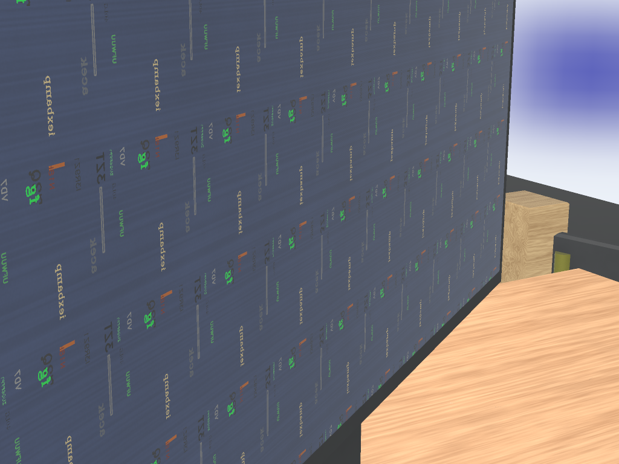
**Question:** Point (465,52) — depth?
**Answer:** 67.8 centimetres.

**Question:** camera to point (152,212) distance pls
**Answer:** 36.5 centimetres.

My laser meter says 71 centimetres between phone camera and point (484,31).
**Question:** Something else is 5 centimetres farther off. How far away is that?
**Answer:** 76 centimetres.

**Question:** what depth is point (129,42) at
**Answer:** 34.1 centimetres.

